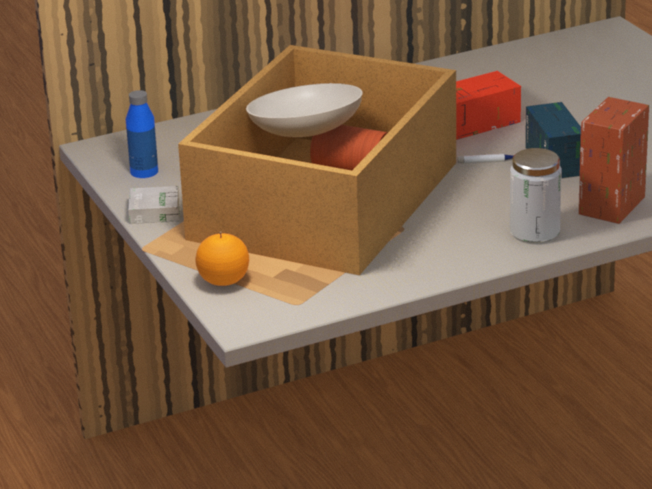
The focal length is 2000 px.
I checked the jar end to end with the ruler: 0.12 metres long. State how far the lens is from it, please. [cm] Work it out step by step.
Actual size ~ 12.0 cm (your figure)
Endpoints: (535, 243), (536, 148)
Apparent size = sqrt((536 - 535)**2 + (243 - 148)**2) = 95 px
Depth = focal length * actual size / apparent size = 2000 * 12.0 / 95 = 252.6 cm
